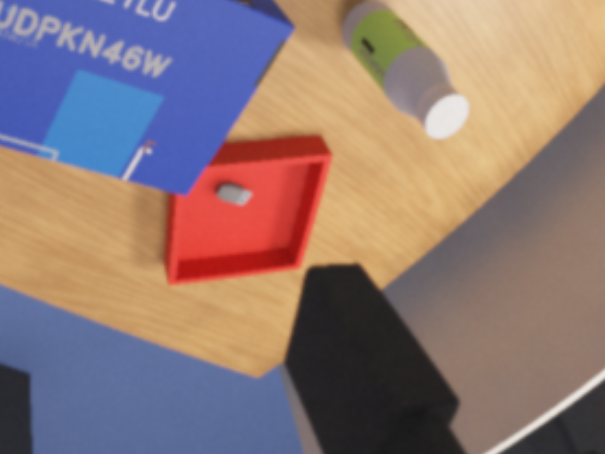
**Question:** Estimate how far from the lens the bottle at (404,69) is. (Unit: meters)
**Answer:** 0.37 metres

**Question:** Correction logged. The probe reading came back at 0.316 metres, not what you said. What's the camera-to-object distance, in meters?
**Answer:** 0.316 metres

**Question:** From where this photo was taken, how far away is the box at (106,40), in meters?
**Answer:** 0.228 metres

